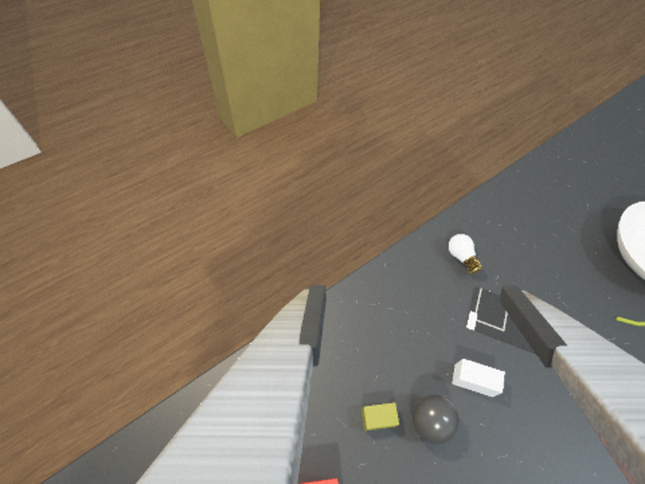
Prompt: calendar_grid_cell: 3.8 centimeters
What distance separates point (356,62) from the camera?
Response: 203 centimeters

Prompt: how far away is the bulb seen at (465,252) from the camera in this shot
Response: 46.4 centimeters

